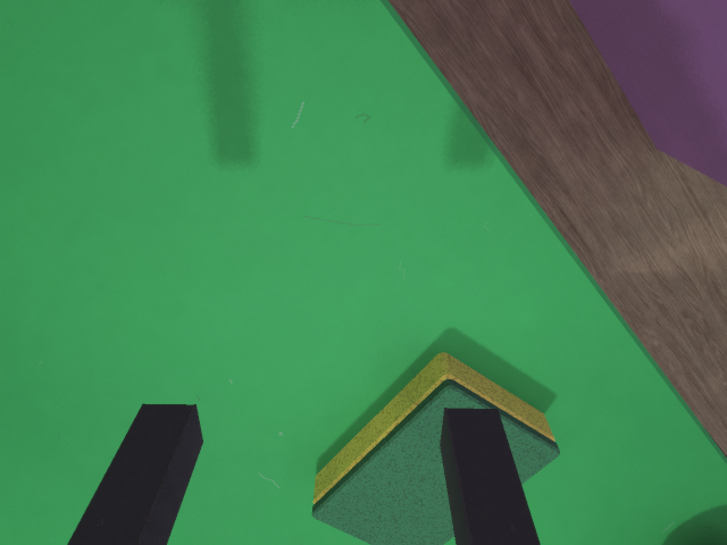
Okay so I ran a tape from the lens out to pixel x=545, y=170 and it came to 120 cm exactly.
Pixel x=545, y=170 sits 120 cm from the camera.
